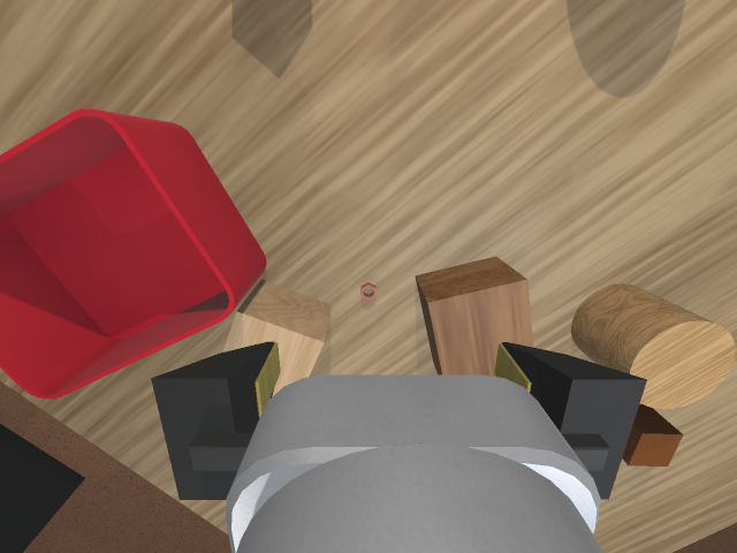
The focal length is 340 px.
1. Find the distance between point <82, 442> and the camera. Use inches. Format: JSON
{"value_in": 51.8}
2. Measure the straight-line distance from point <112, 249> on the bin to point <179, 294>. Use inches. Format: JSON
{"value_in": 1.8}
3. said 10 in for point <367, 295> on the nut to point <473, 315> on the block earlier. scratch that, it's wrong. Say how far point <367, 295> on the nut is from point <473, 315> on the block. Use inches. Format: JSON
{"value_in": 2.8}
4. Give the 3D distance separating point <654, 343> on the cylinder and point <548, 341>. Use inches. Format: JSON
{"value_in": 2.6}
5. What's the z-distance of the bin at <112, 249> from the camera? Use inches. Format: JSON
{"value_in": 8.2}
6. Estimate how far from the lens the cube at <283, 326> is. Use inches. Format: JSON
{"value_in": 7.1}
